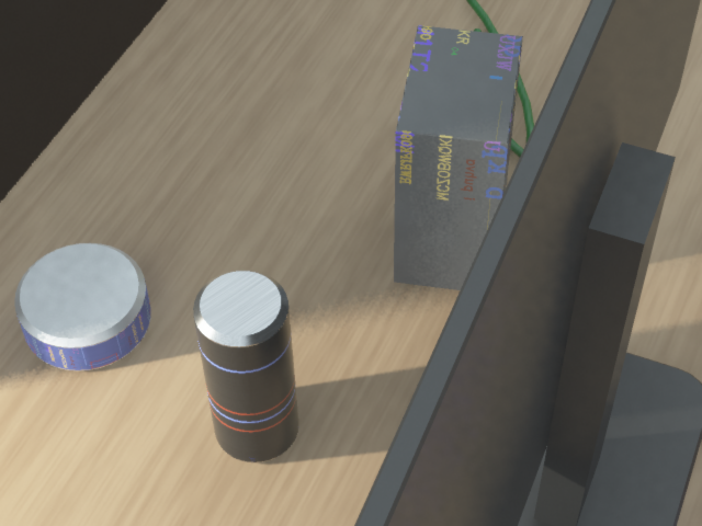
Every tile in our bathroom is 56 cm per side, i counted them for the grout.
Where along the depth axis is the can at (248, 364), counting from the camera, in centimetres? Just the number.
75.9
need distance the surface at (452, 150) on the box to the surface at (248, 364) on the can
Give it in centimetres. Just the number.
18.1
